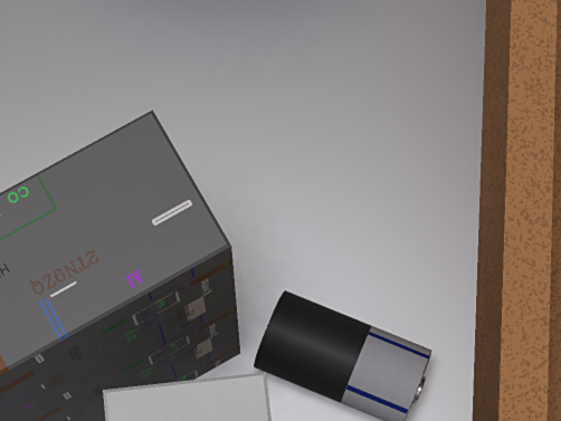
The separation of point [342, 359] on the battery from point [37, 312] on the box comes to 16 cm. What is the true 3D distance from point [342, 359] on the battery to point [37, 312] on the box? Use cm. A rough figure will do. 16
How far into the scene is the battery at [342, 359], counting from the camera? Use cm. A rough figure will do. 59
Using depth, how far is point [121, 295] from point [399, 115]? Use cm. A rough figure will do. 20
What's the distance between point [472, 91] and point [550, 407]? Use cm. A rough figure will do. 11
